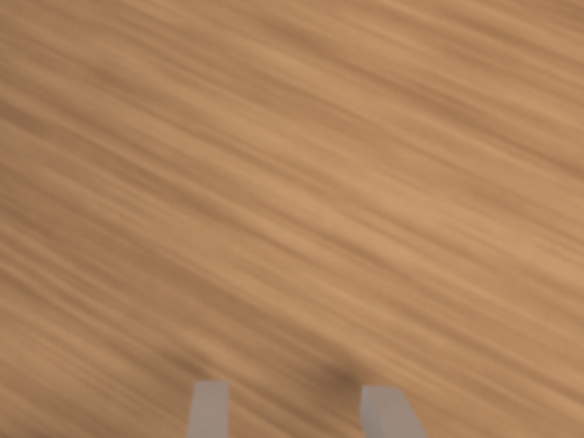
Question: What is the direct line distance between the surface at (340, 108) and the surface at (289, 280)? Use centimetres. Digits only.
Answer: 2.8

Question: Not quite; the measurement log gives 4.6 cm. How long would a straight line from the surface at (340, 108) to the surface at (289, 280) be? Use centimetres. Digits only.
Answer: 4.6

